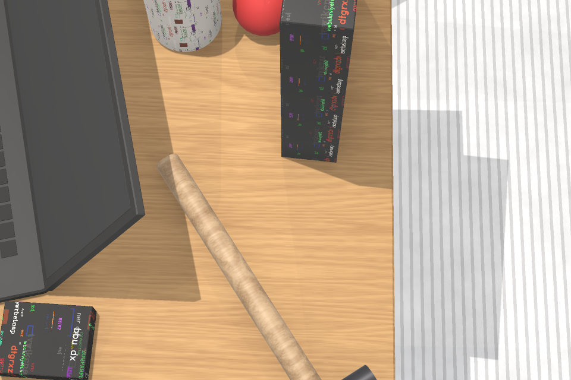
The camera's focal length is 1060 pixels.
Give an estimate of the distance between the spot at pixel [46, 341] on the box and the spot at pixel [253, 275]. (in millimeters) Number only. 206
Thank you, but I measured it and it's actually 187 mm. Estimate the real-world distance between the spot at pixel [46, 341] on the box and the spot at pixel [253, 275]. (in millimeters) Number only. 187
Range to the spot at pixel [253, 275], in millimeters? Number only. 934
